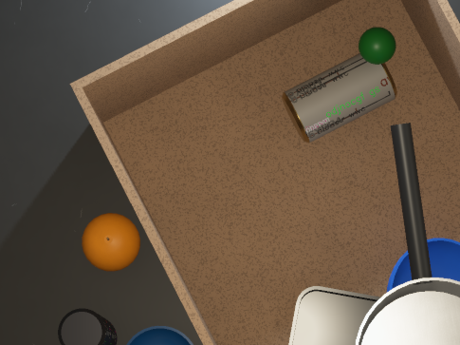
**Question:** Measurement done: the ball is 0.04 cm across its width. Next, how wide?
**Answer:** About 0.04 m, going by the photo. Is 0.04 cm a typo?

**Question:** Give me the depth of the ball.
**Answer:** Roughly 2.12 m

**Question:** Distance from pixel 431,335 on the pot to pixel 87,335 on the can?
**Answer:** Roughly 0.38 m

